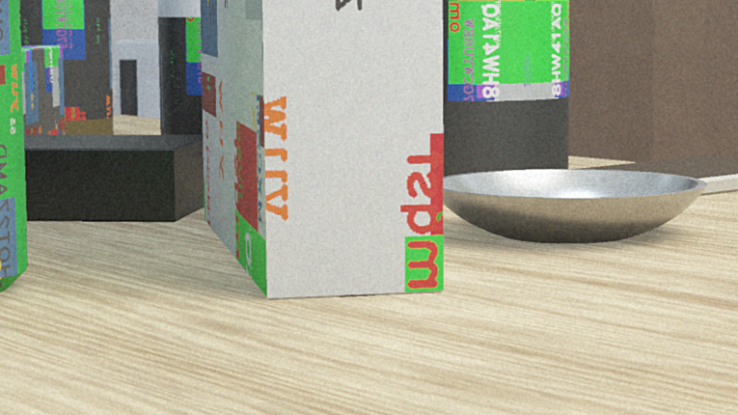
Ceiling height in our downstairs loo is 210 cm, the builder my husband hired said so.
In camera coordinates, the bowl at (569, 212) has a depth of 61.3 cm.
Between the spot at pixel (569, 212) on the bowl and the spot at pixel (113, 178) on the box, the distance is 20.1 cm.
